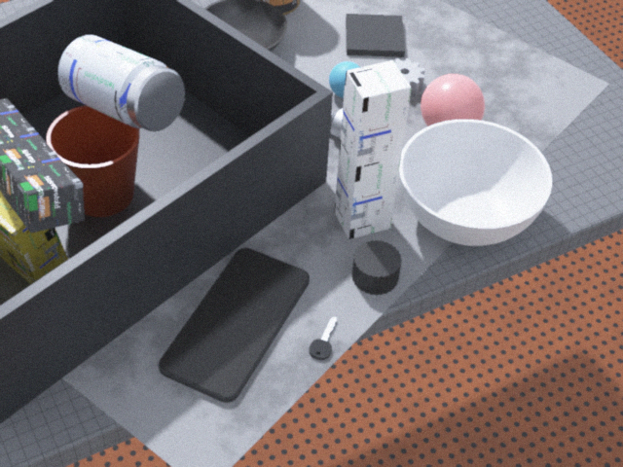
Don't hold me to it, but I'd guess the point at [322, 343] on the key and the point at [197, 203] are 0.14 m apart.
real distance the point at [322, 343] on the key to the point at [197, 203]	0.17 m
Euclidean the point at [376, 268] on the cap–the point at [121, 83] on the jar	0.28 m
